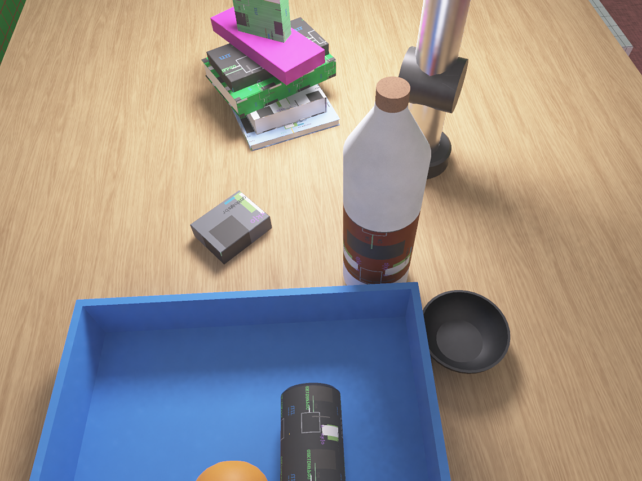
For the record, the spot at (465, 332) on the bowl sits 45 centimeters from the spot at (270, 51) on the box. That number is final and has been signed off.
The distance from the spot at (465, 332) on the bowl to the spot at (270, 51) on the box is 45 centimeters.
